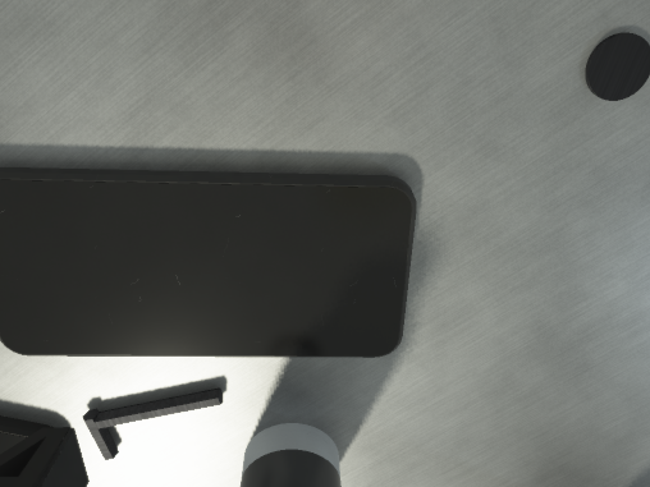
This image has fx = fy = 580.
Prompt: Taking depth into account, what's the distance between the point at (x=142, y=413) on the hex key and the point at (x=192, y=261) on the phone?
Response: About 3 inches.

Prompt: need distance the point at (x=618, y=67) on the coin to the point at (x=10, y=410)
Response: Around 10.3 inches.

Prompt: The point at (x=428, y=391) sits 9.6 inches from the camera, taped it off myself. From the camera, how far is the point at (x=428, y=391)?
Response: The answer is 9.6 inches.

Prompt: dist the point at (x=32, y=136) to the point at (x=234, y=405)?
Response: 5.1 inches

